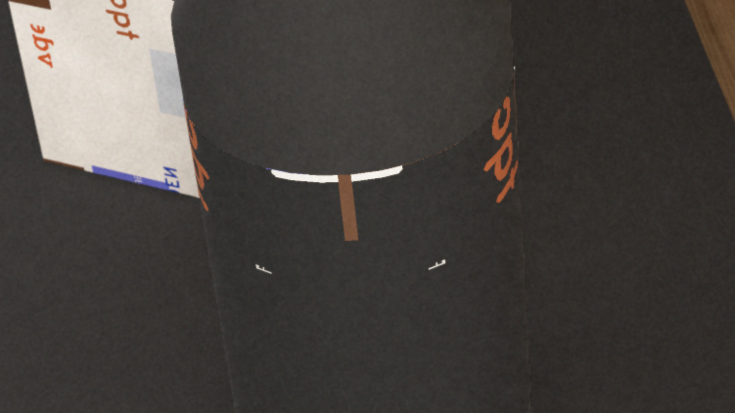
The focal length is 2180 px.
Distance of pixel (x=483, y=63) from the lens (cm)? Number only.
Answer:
36.3
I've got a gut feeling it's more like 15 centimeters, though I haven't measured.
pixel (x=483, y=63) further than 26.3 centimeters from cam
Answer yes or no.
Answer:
yes
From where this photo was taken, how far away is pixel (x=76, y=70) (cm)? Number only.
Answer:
50.3
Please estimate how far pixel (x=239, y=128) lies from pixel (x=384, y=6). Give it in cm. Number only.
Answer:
3.3
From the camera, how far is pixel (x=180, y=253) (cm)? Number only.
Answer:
49.6
